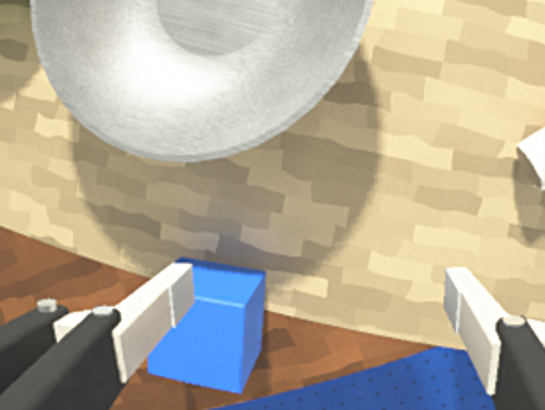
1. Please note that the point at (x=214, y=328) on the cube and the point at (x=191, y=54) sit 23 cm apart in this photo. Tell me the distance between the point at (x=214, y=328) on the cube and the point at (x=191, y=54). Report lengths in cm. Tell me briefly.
From what you told me, 23 cm.
